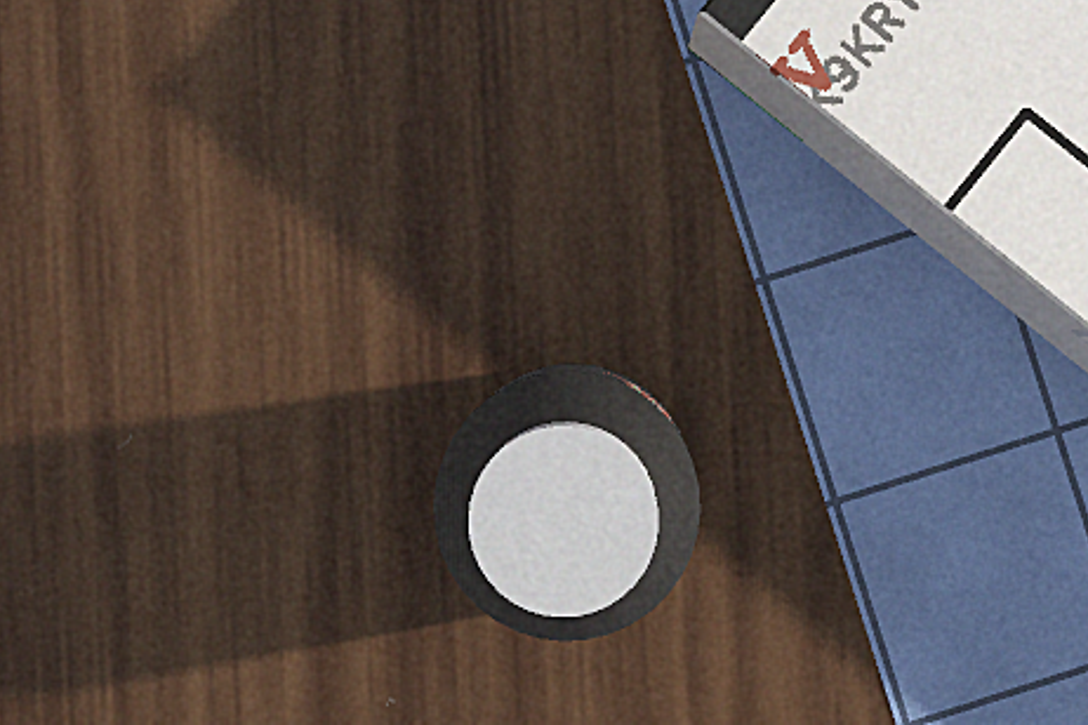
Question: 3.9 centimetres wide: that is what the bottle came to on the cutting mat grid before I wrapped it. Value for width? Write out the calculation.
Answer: Real size ≈ 3.9 cm, as given
No estimate is needed, so the answer is 3.9 cm.
